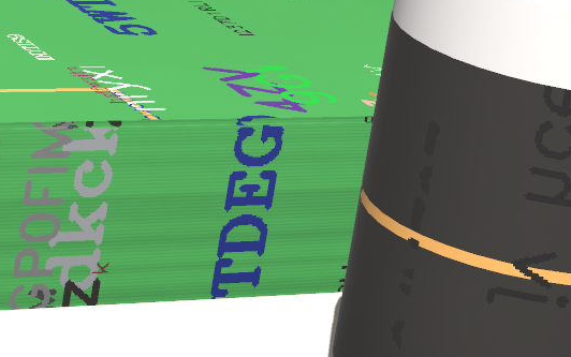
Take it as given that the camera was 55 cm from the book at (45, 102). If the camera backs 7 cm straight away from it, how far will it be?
62 cm
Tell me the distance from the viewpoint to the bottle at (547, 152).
around 47 cm
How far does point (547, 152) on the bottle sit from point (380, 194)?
around 3.4 cm
